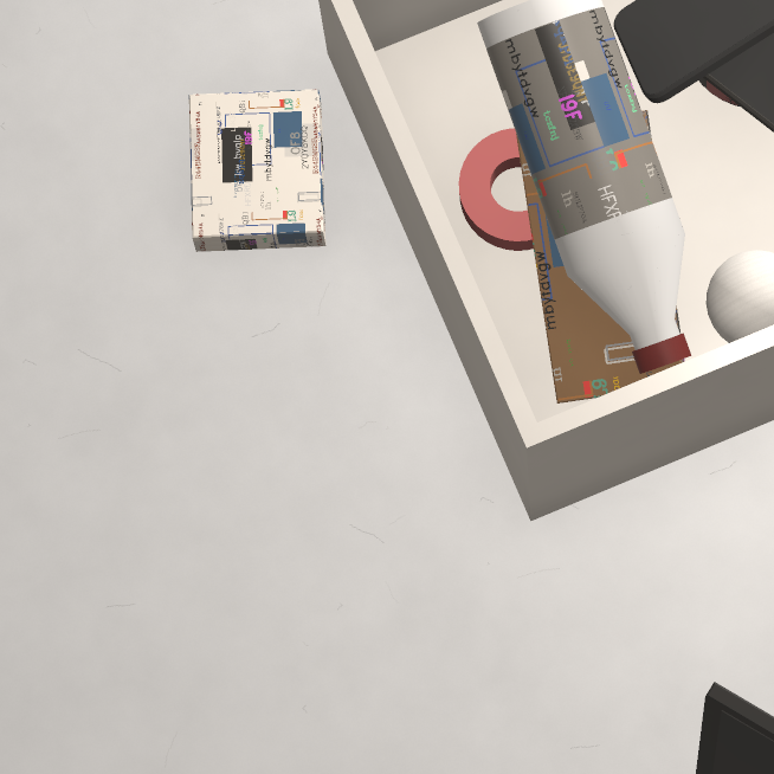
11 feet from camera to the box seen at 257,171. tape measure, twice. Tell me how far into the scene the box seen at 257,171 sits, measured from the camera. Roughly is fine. 11 feet
